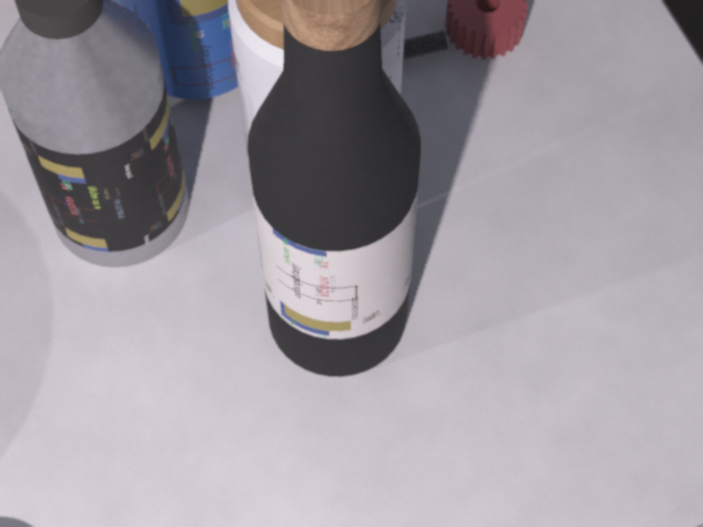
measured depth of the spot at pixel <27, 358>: 60.4 centimeters
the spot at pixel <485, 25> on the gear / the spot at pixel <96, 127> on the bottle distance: 21.4 centimeters
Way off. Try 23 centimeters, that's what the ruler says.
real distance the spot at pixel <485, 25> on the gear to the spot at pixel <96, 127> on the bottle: 23 centimeters
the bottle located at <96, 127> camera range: 56.3 centimeters
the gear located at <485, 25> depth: 70.8 centimeters
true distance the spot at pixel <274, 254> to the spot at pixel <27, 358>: 15.5 centimeters
